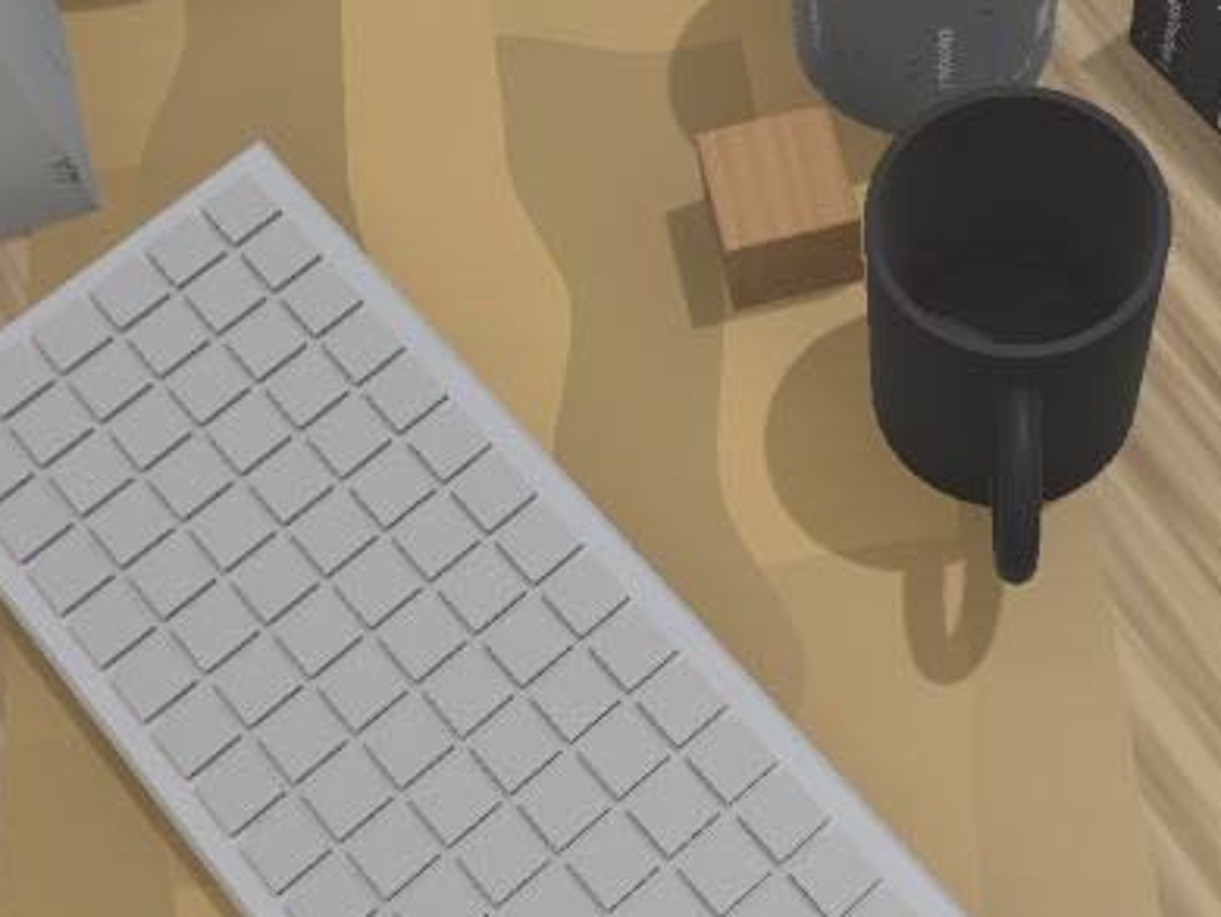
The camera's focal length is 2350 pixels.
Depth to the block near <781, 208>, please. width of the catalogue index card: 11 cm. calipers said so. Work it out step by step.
Physical size: about 3.8 cm
Edges: (711, 223), (851, 189)
Apparent size = sqrt((851 - 711)^2 + (223 - 189)^2) = 144 px
Depth = focal length * physical size / apparent size = 2350 * 3.8 / 144 = 62.0 cm
